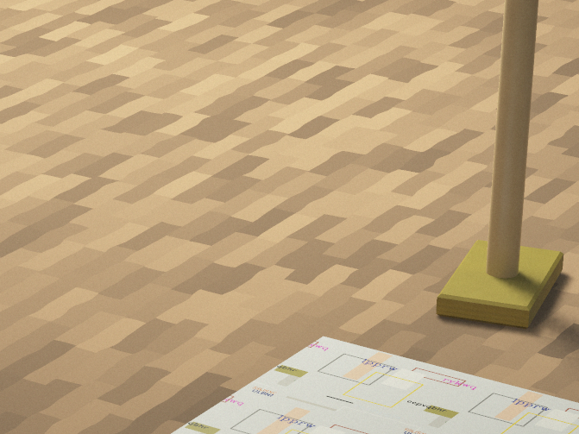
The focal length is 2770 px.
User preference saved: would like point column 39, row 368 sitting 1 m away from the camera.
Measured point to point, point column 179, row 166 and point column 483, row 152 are 0.2 m apart.
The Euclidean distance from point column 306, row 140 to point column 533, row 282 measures 0.3 m.
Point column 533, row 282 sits 1.8 m from the camera.
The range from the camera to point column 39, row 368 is 1.6 m.
